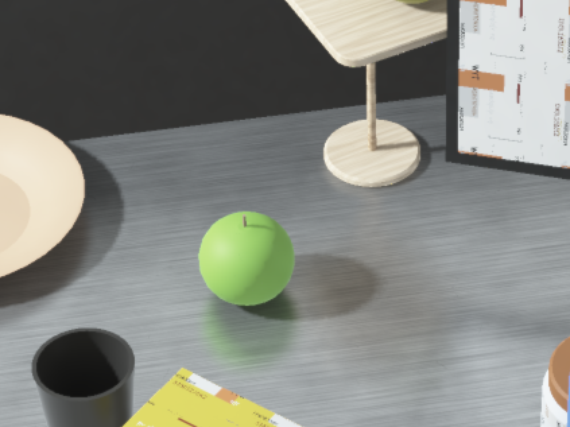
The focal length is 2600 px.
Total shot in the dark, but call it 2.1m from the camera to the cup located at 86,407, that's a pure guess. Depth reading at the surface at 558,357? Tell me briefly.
Close to 1.64m.

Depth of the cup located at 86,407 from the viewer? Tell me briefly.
Estimated at 1.65m.

